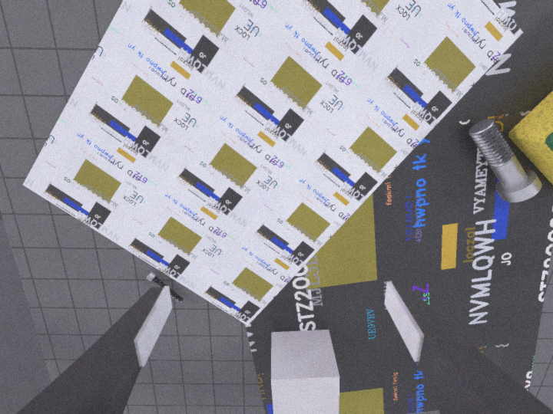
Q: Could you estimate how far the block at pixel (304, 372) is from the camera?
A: Roughly 23.8 cm.
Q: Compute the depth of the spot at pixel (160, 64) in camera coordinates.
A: I'd estimate 20.7 cm.
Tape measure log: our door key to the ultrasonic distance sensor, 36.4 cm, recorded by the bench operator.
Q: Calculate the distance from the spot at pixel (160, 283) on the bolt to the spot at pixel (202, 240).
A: ~5.3 cm
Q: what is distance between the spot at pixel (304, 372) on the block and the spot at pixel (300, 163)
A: Looks like 15.9 cm.
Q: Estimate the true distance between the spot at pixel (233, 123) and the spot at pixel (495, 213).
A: Just about 21.3 cm.
